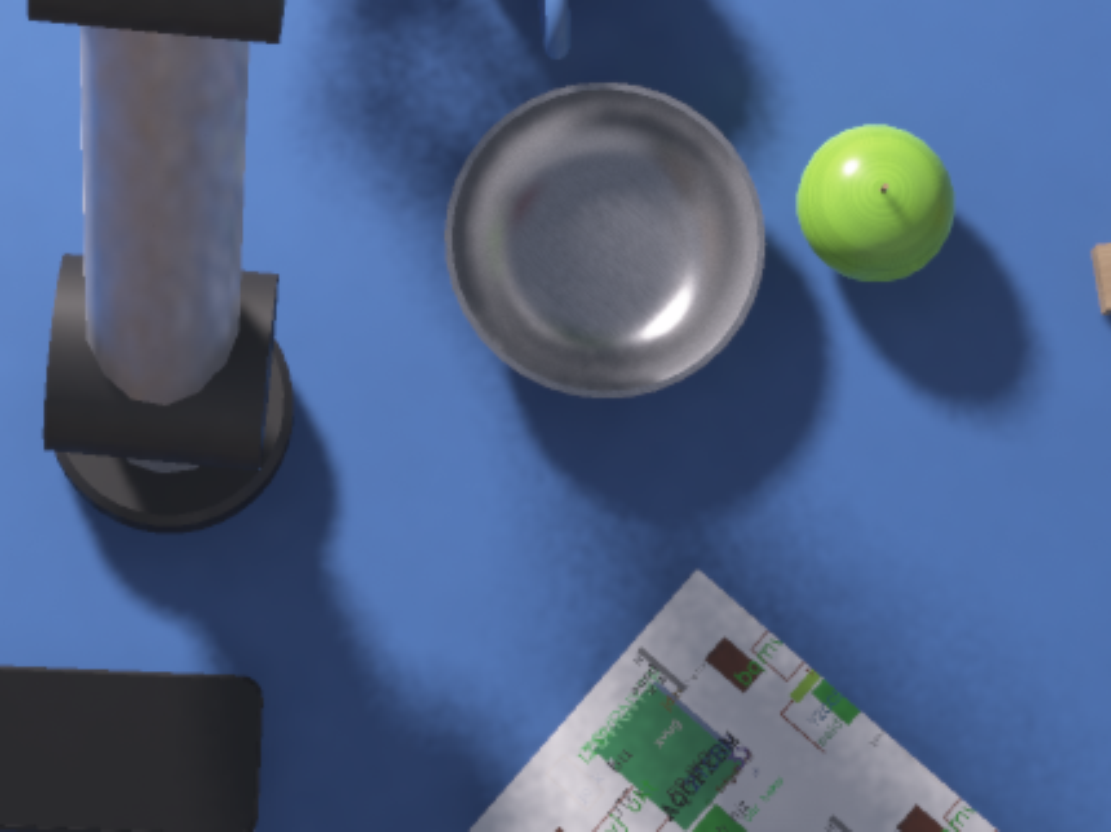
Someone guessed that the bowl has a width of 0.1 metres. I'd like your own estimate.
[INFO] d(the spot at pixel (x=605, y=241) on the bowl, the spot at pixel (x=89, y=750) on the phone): 0.31 metres
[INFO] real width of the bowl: 0.13 metres
